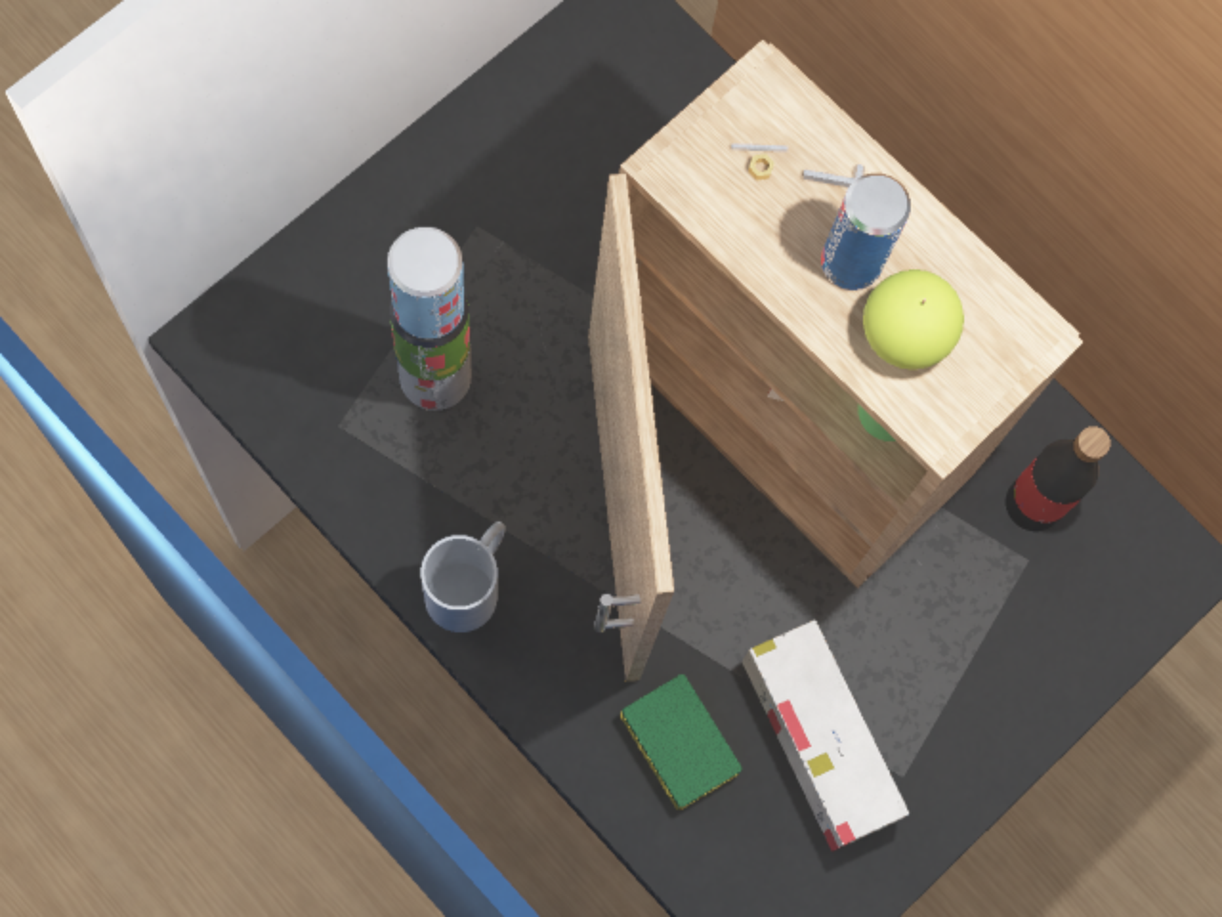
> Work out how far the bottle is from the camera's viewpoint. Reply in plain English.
That's 6.7 ft.
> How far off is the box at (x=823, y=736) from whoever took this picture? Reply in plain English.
It's 6.8 ft away.
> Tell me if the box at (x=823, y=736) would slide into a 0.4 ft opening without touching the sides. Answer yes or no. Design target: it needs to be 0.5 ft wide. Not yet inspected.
Yes.
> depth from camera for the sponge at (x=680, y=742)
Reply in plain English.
I'd say 6.9 ft.
